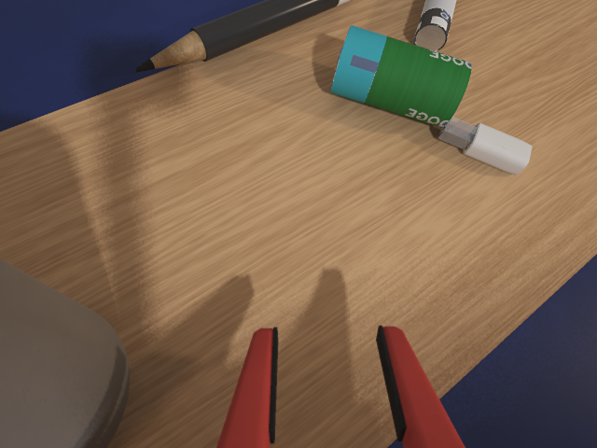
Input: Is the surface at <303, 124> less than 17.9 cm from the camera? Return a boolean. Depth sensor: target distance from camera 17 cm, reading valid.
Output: true
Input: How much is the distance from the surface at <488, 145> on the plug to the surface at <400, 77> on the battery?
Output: approximately 4.9 cm
